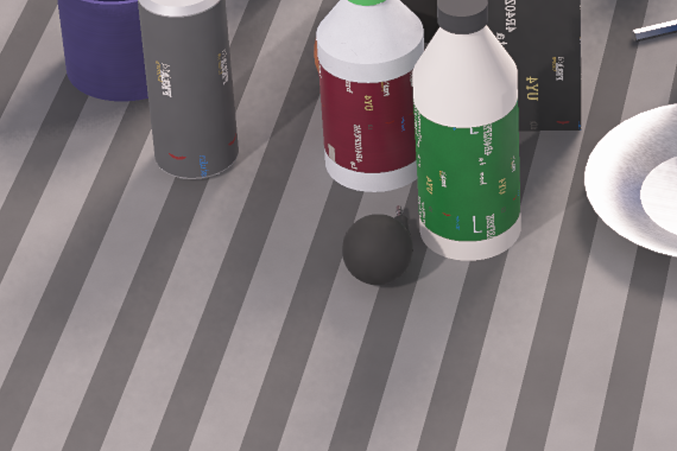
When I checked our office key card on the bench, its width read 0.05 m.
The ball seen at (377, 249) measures 0.04 m across.
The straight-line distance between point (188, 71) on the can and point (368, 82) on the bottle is 0.11 m.
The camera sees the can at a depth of 1.91 m.
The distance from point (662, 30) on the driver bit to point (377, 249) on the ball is 0.32 m.
